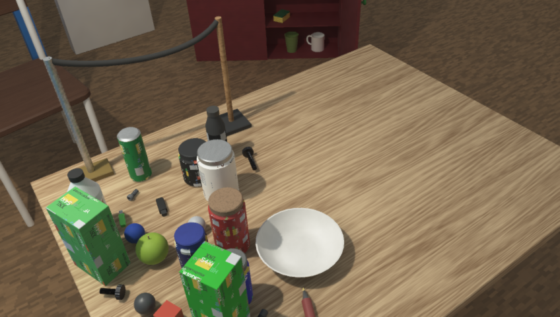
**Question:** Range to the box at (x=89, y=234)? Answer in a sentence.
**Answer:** Seen from the camera, the box at (x=89, y=234) lies at a depth of 88 centimetres.

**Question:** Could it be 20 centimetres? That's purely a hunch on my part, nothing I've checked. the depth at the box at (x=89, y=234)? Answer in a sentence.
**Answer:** The depth at the box at (x=89, y=234) is 88 centimetres.

